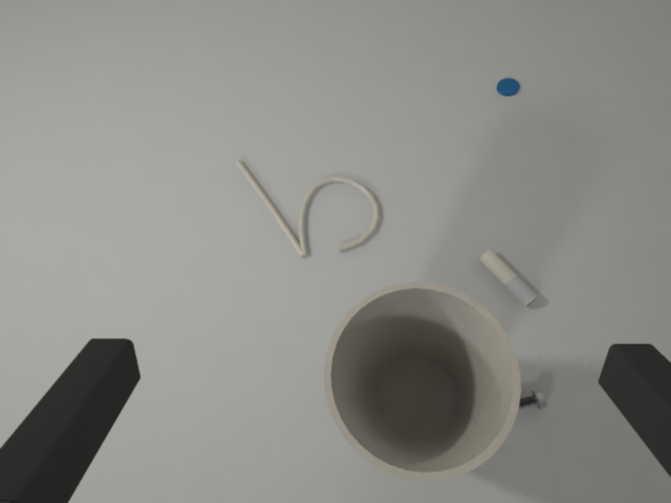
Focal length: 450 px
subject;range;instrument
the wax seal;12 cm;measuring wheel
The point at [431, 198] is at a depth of 34 cm.
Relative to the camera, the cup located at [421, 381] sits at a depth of 29 cm.
